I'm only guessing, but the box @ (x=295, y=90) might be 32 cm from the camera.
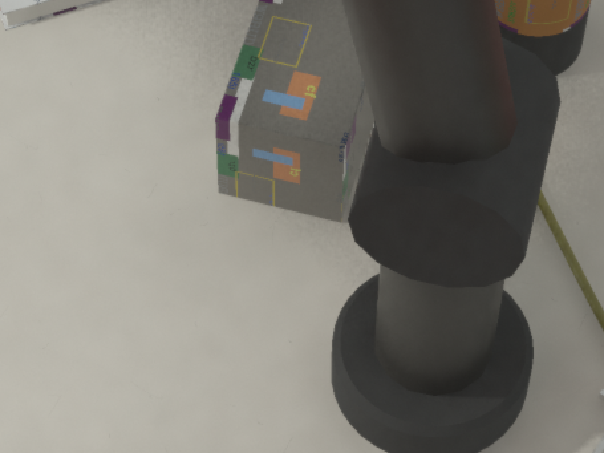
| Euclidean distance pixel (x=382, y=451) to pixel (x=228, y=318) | 10.8 cm. |
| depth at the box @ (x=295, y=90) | 111.3 cm. |
